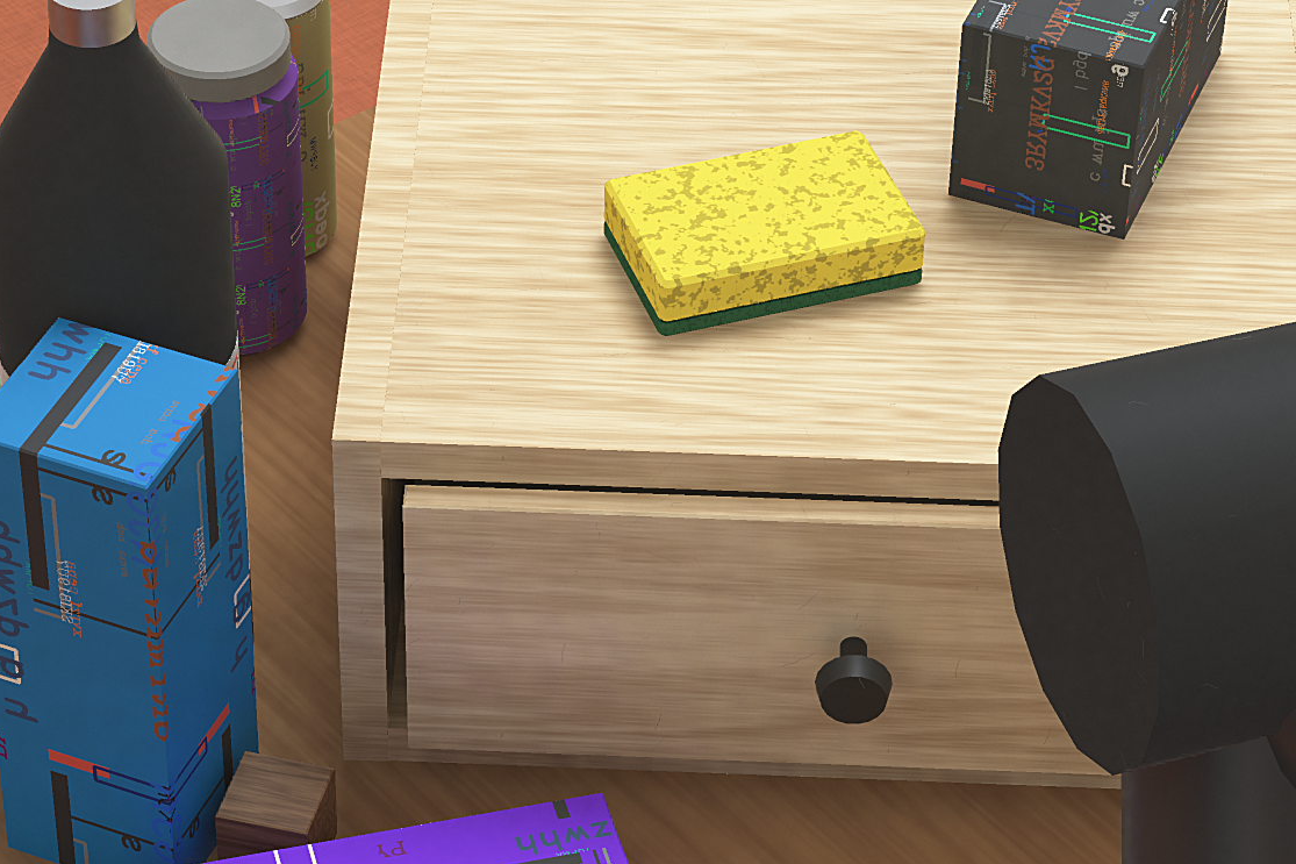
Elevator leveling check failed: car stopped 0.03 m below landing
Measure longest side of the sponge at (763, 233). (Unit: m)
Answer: 0.11 m
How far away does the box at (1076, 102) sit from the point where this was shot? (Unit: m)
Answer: 1.6 m
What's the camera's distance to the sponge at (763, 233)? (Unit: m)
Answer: 1.59 m
